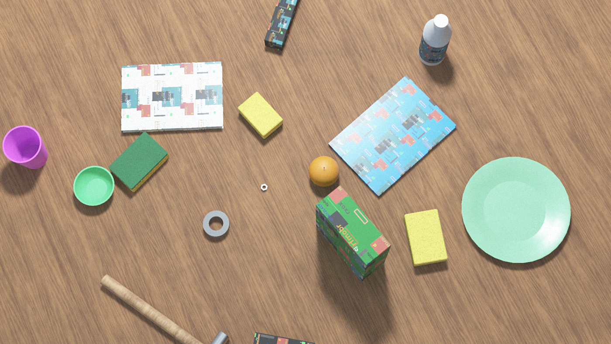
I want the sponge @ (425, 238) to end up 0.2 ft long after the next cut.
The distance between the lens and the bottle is 6.9 ft.
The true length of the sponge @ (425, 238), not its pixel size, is 0.4 ft.
